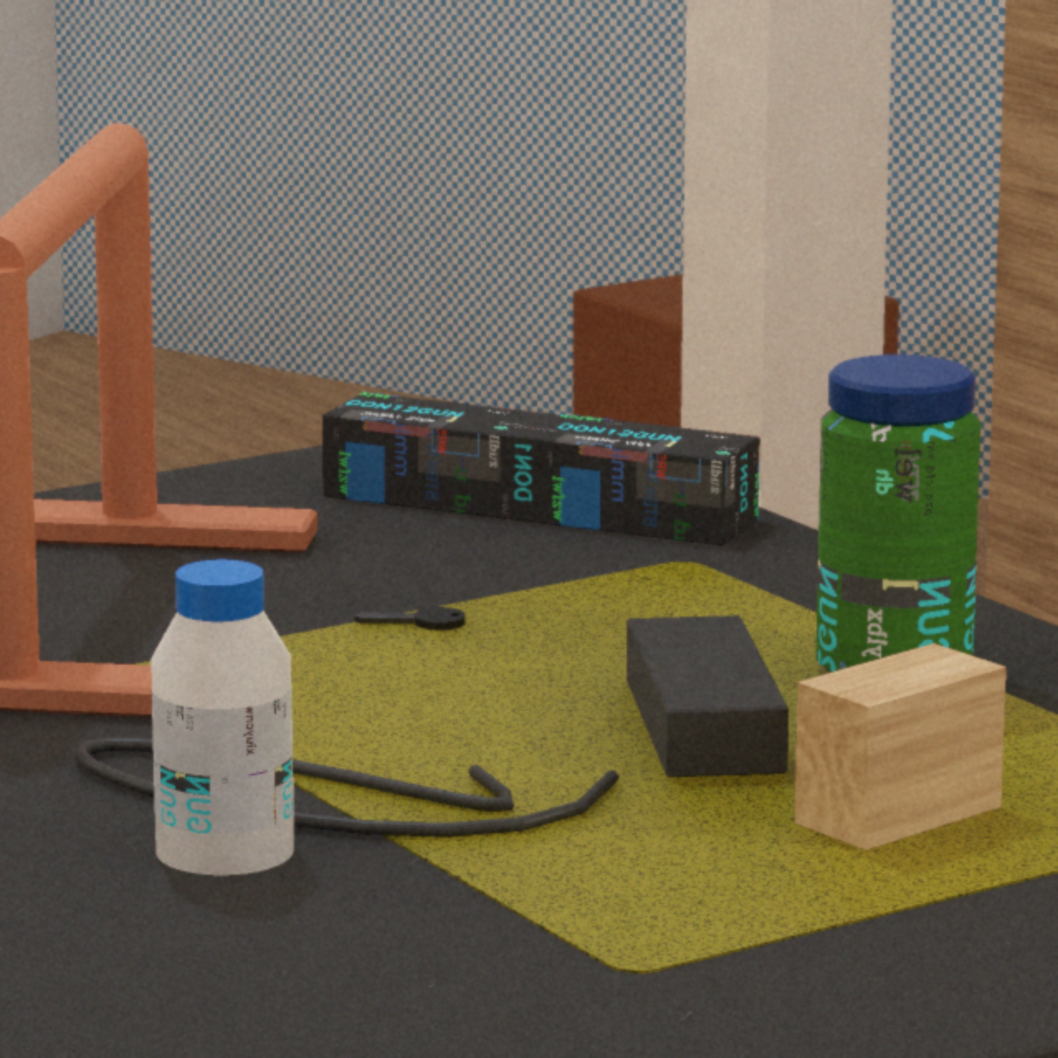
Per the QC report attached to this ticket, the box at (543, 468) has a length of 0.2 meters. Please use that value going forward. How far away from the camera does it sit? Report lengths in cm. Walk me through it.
True size ≈ 20.0 cm (as stated)
Opposite edges: (323, 444), (758, 492)
Size in pixels = √((758 − 323)² + (492 − 444)²) = 438 px
Focal length ≈ 4210 px
Depth = focal length × true size ÷ size in pixels = 4210 × 20.0 ÷ 438 = 192.2 cm
